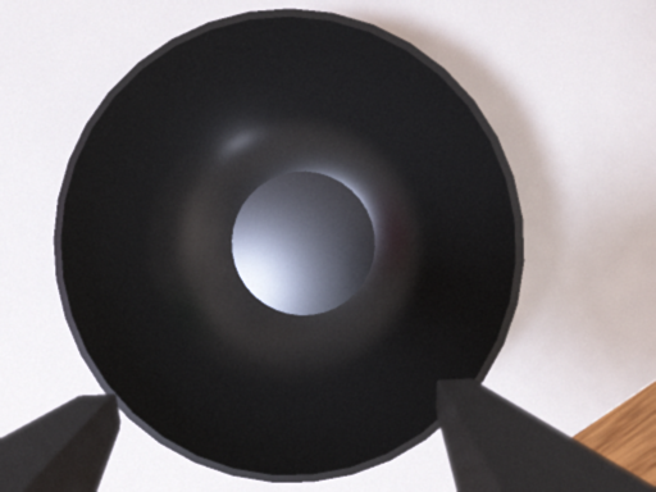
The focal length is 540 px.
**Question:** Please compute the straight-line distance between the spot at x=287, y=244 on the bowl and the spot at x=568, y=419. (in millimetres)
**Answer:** 164 millimetres

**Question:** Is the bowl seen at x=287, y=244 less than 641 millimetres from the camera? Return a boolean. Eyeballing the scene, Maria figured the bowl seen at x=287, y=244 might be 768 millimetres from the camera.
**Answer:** True

